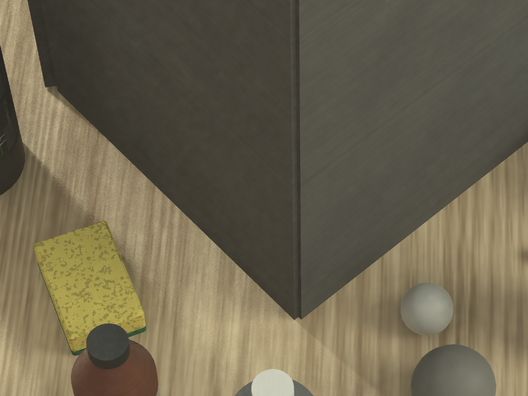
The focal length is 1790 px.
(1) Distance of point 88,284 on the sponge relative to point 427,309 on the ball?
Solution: Somewhere around 0.27 m.
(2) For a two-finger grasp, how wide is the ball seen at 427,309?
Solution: Approximately 0.04 m.
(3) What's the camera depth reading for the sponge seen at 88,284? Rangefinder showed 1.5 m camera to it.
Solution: It's 1.5 m away.
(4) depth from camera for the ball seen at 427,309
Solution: Depth: 1.48 m.
